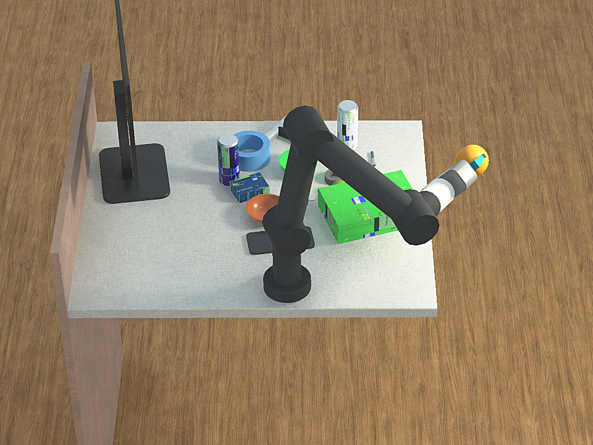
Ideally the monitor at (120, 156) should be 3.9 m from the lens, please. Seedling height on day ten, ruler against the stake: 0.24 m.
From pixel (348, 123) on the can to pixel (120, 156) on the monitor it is 0.59 m.
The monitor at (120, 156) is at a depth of 4.22 m.
